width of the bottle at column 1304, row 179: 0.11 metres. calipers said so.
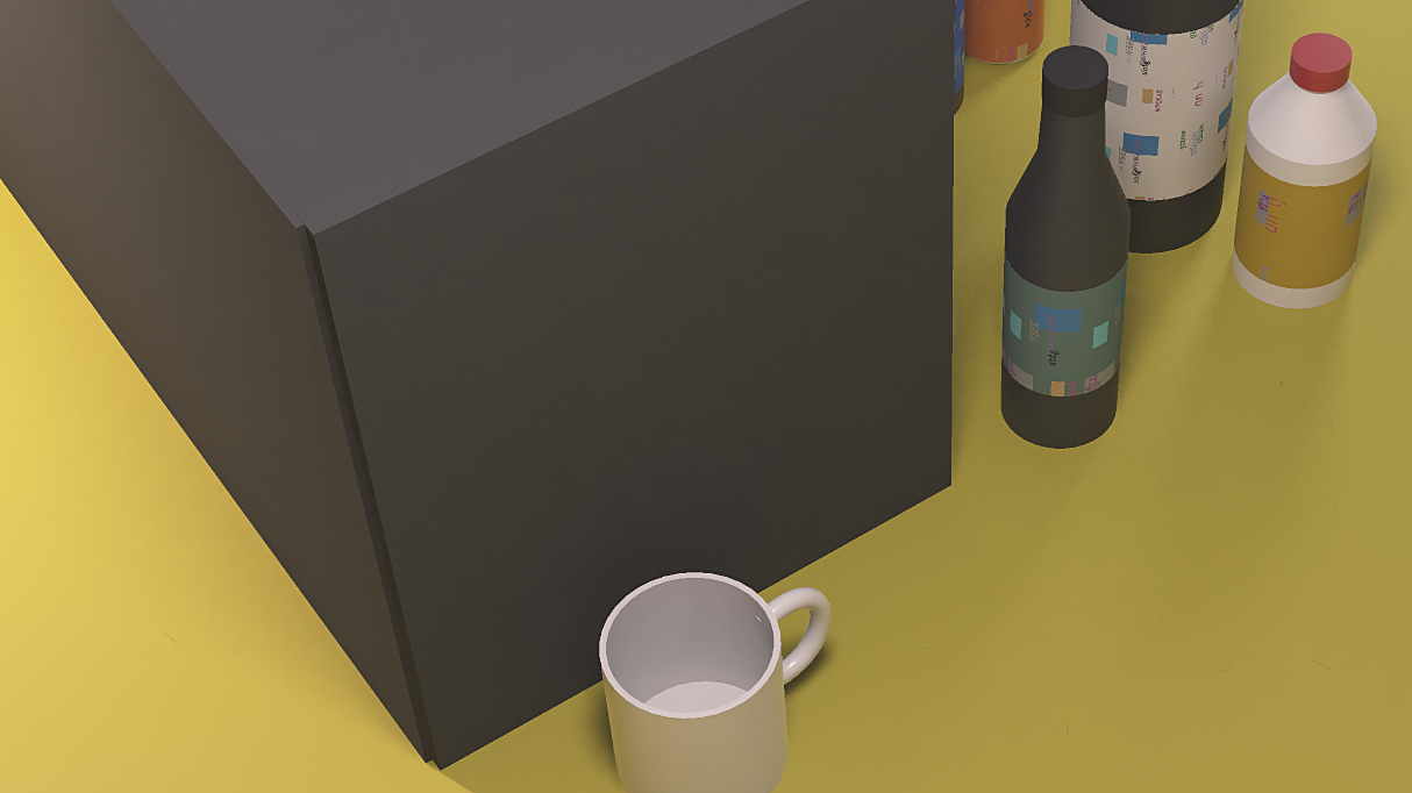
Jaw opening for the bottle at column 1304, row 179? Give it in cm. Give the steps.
Real size ≈ 11.0 cm (your figure)
There's nothing to calculate: the width is 11.0 cm.
